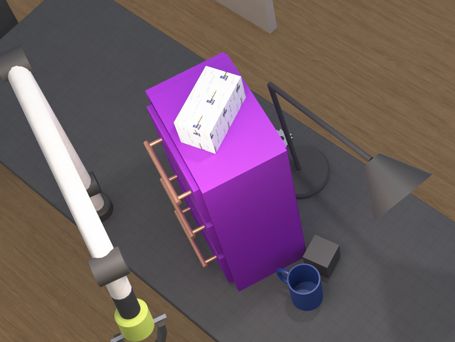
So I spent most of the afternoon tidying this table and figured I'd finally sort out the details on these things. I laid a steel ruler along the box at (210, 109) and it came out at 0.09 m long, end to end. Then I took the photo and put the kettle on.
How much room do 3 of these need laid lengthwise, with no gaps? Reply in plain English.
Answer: Going by the figure you gave, it's 0.27 m.
